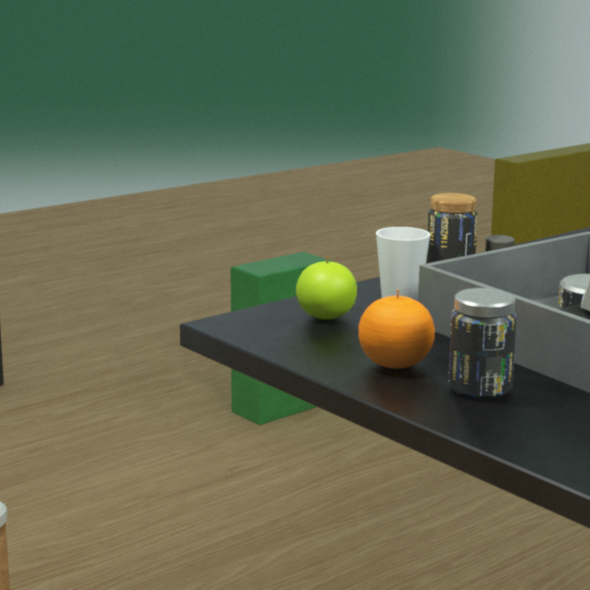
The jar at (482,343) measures 0.07 metres across.
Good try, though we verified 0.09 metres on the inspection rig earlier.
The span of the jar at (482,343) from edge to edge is 0.09 metres.
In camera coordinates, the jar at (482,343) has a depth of 1.76 metres.
